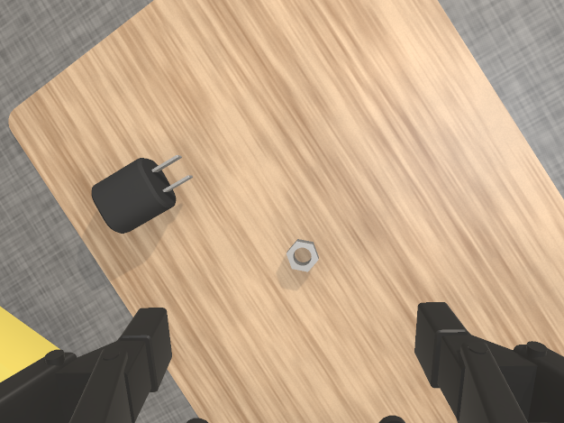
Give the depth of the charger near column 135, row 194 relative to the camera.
Around 21.4 cm.
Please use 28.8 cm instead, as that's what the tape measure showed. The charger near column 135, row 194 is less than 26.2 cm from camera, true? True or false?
False.
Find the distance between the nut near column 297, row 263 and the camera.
The depth is 30.8 cm.
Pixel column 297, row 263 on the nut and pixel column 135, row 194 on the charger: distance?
13 cm
